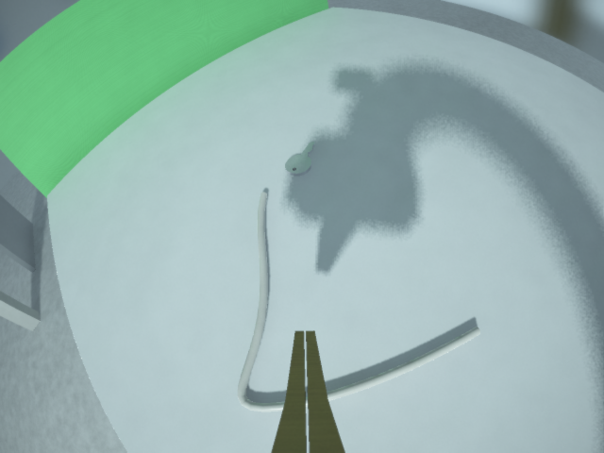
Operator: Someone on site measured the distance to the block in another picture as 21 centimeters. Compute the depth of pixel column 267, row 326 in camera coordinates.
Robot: It's 18.6 centimeters away.
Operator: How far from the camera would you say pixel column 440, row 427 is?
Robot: 12.6 centimeters.
